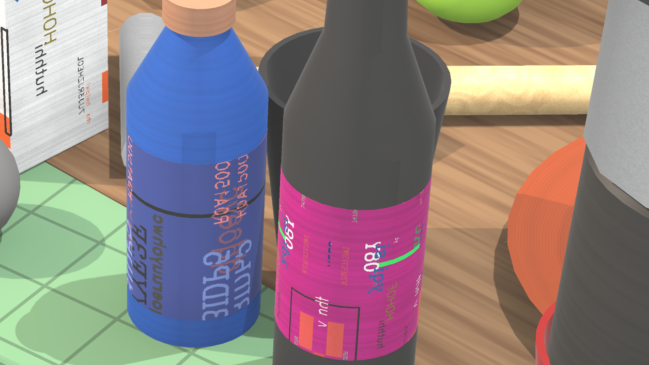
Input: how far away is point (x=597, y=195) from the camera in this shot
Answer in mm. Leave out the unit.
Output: 485
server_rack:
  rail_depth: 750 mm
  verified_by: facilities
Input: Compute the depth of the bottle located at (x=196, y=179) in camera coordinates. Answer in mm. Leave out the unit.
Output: 925
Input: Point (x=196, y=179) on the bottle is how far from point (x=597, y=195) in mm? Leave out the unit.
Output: 455
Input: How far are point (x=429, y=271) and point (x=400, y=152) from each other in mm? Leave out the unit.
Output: 178
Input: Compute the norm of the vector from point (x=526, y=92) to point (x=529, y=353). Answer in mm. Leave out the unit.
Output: 184
